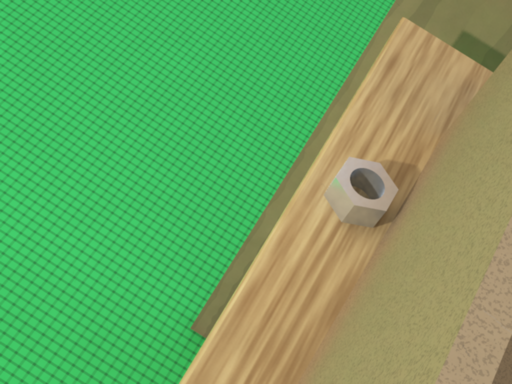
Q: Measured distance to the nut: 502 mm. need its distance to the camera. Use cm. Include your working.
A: Depth ≈ 50.2 cm (given)
So the depth is 50.2 cm.
